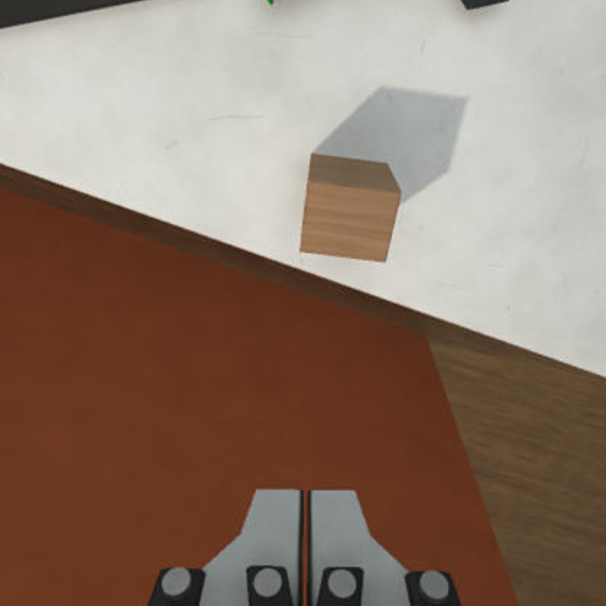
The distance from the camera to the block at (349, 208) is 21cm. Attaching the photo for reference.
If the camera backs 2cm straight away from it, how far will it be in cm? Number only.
23
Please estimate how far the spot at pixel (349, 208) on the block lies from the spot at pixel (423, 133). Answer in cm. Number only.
7
